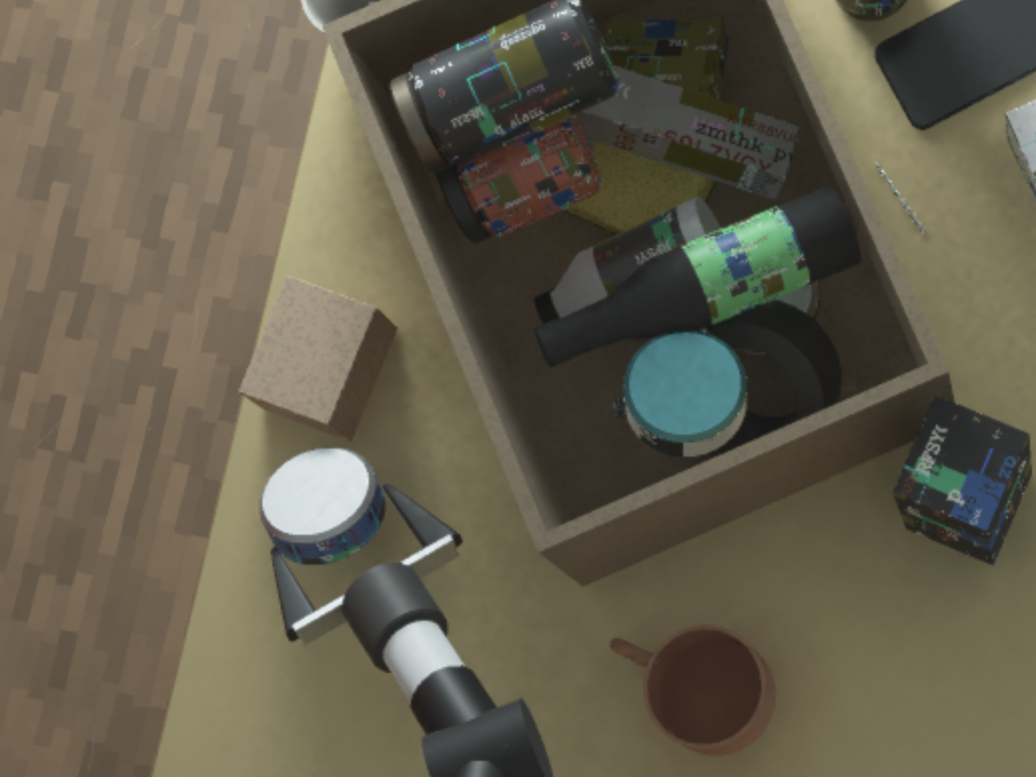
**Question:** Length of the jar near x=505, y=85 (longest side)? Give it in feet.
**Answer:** 0.5 feet

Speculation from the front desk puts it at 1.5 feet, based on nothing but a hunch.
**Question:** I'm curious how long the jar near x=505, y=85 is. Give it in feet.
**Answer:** 0.5 feet

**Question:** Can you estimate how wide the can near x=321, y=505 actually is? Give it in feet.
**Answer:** 0.3 feet

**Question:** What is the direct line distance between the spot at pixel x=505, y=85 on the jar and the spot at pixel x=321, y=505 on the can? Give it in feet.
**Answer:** 1.1 feet

